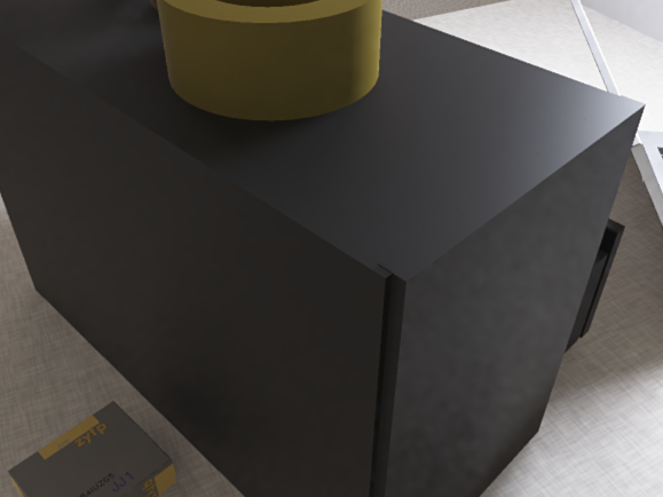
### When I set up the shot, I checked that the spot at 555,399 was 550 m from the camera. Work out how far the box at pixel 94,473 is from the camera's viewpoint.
467 millimeters

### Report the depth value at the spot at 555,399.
Roughly 551 millimeters. The 550 m figure must have the wrong number or unit.

